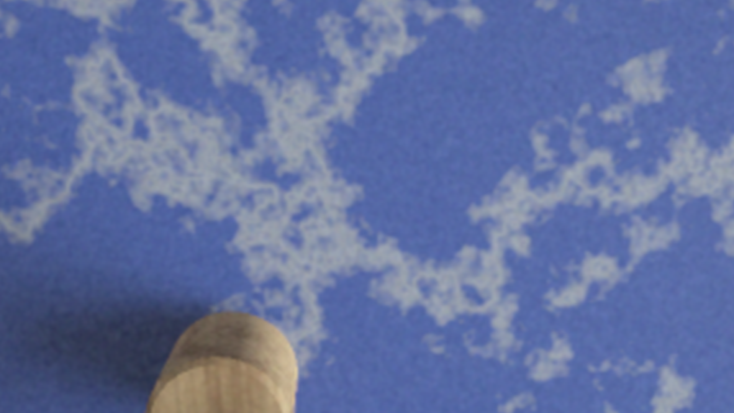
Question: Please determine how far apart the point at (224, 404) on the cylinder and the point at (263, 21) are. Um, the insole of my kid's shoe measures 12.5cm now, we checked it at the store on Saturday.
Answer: 7.6cm

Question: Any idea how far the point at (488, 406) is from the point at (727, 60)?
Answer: 8.9cm

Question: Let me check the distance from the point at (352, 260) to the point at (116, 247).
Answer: 5.1cm

